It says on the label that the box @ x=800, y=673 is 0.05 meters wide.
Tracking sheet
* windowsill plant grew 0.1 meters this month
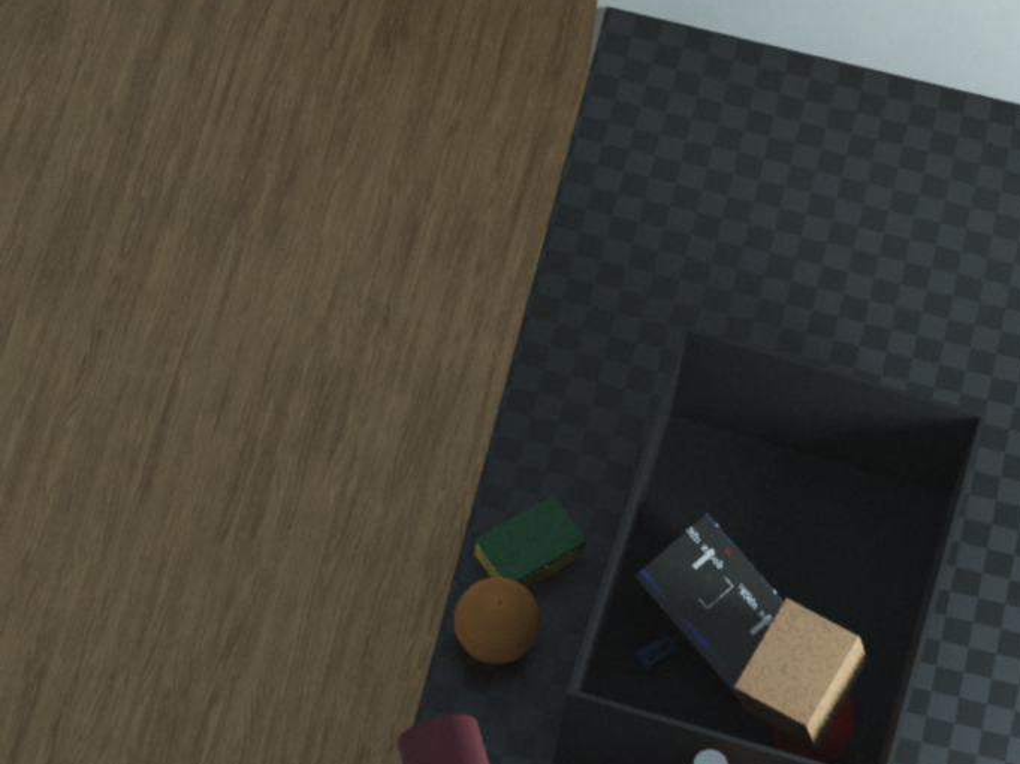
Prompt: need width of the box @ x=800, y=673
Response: 0.05 meters

